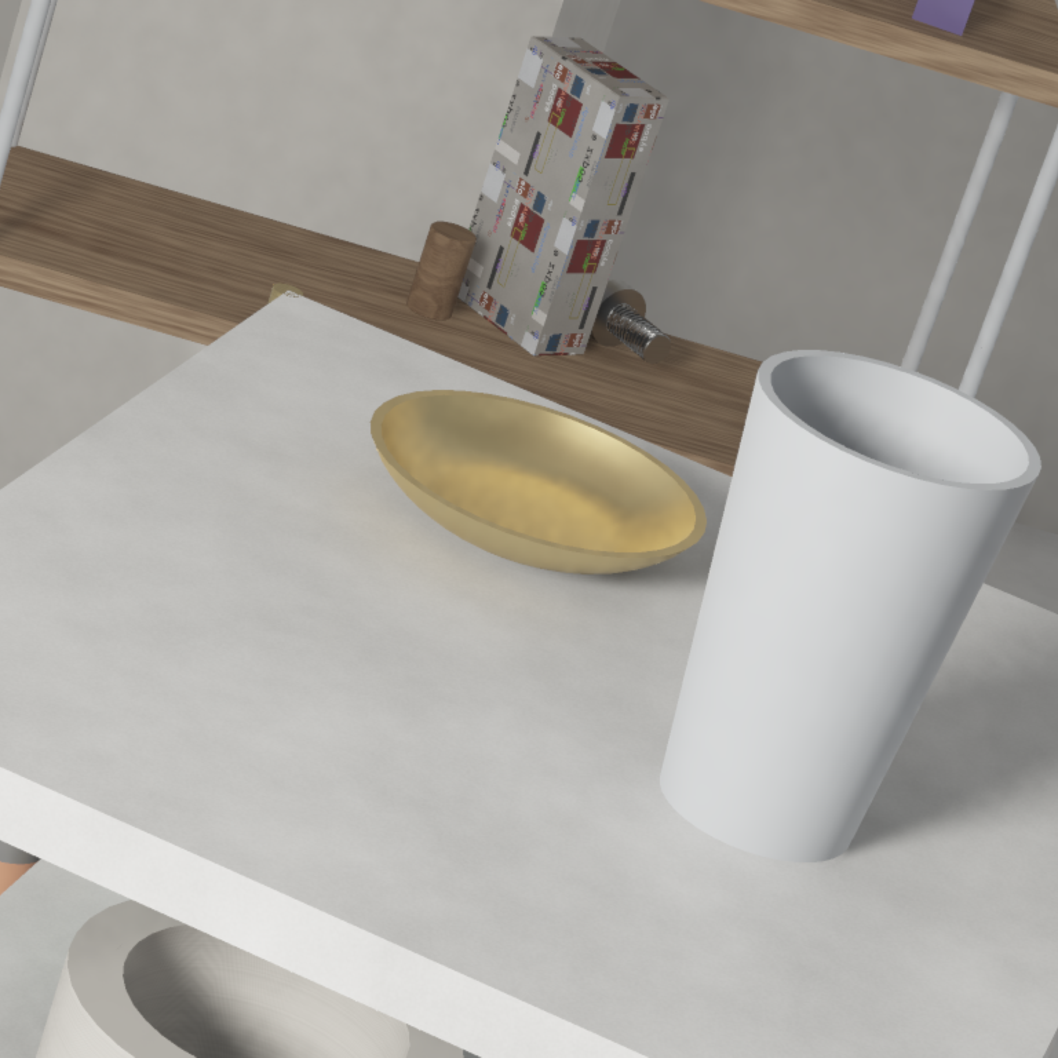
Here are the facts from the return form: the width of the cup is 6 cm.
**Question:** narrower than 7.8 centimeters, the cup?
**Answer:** yes

